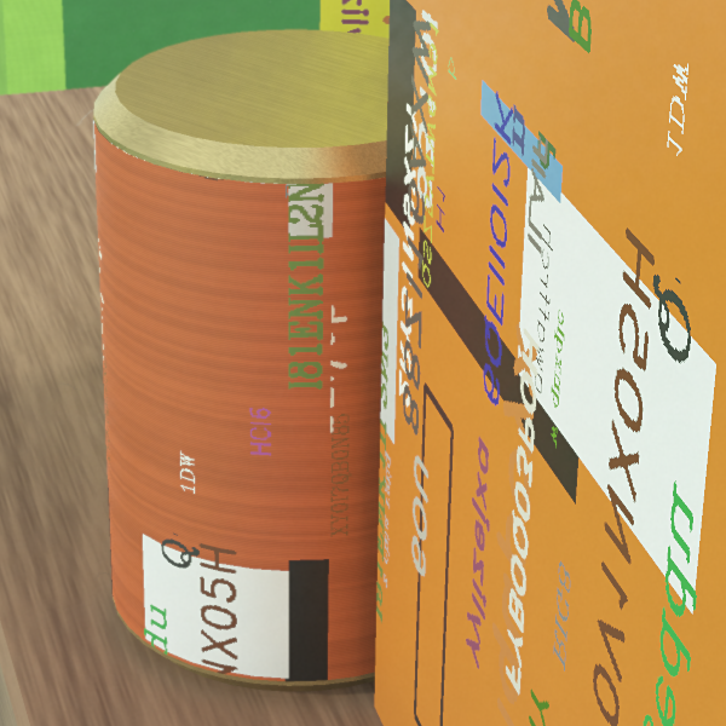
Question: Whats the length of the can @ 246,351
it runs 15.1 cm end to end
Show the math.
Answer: True span = 15.1 cm (your figure)
So the length is 15.1 cm.
